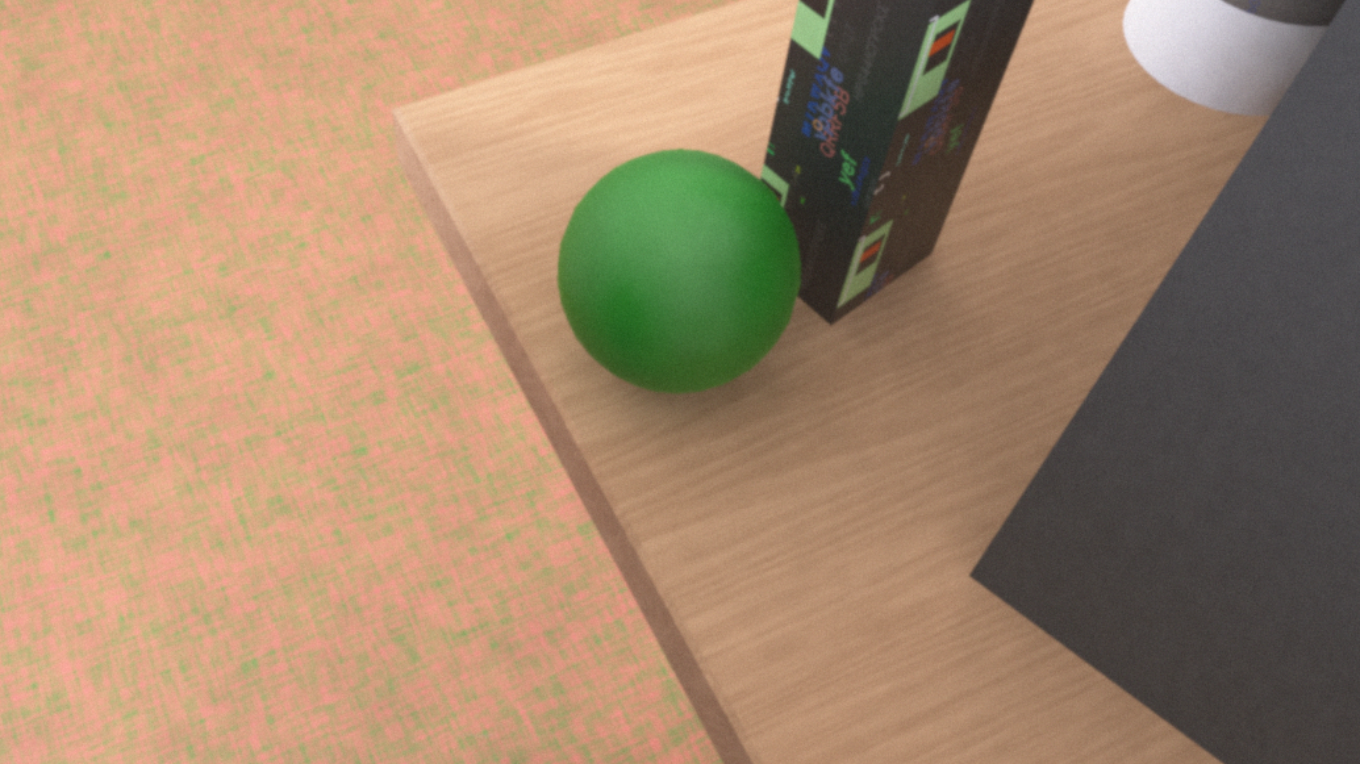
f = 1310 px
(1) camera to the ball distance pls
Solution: 13.3 in
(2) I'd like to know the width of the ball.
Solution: 2.6 in
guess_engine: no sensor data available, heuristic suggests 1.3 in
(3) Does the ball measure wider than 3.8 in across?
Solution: Nope
